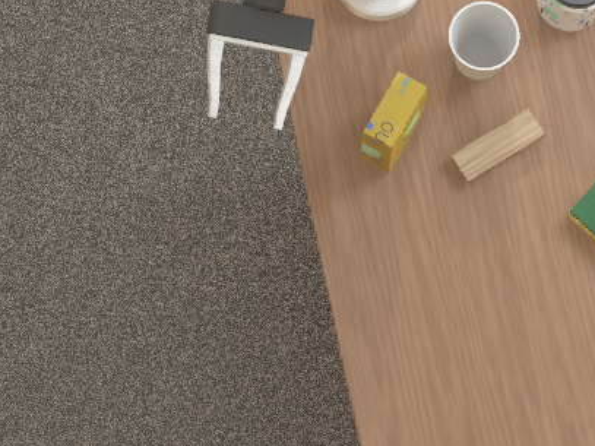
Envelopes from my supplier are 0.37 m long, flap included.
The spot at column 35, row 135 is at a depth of 4 m.
